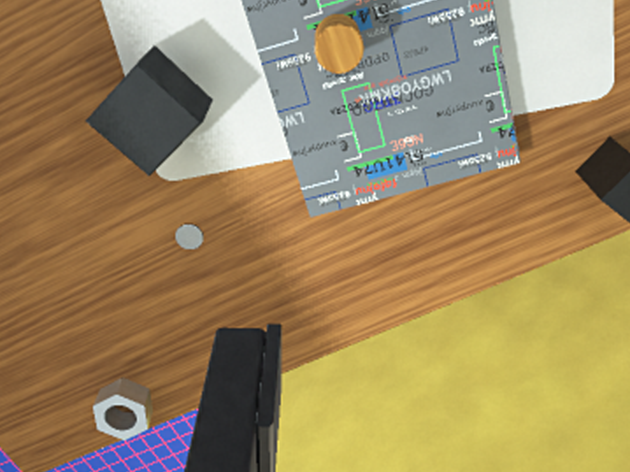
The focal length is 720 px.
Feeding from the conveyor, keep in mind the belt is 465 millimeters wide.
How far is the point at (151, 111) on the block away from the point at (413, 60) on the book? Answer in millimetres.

154 millimeters

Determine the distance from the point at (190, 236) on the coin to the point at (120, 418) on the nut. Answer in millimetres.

168 millimeters

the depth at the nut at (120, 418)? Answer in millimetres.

551 millimeters

